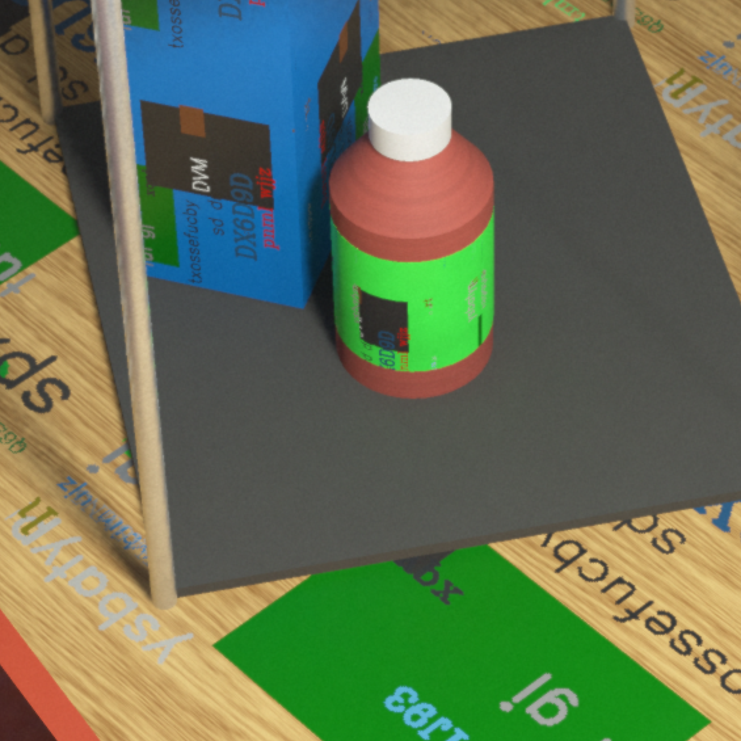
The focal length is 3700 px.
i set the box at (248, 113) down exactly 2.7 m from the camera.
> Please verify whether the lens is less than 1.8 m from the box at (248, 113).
no
